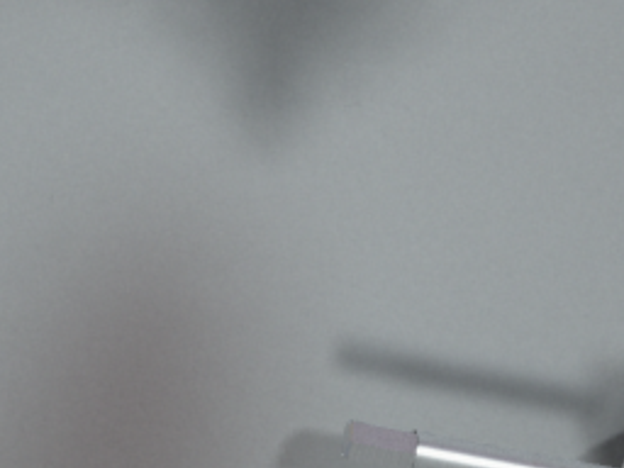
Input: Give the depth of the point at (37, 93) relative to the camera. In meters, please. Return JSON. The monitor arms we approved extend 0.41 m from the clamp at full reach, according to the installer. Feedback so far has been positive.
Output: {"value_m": 0.135}
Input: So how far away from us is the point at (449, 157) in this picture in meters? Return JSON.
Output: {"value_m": 0.14}
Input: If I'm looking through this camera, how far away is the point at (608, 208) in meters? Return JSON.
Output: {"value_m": 0.144}
